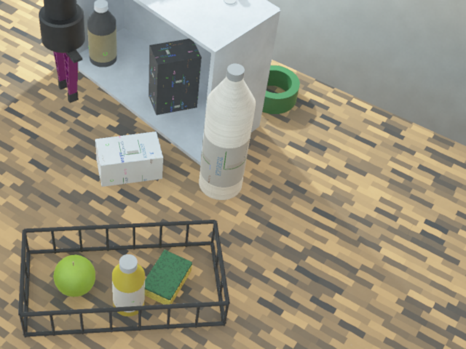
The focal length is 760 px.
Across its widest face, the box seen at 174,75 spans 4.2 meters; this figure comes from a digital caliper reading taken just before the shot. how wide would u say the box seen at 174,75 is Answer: It looks closer to 0.11 meters, so I'd double-check that 4.2 meters.
